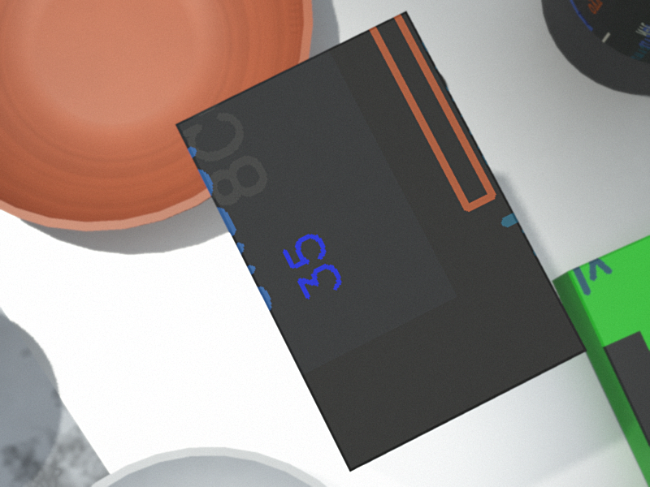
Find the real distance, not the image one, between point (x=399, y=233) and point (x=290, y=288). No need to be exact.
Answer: 3 centimeters.
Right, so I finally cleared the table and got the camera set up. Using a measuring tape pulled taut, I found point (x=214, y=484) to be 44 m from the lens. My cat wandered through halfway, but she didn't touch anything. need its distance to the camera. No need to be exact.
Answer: It looks closer to 44 centimeters, so I'd double-check that 44 m.
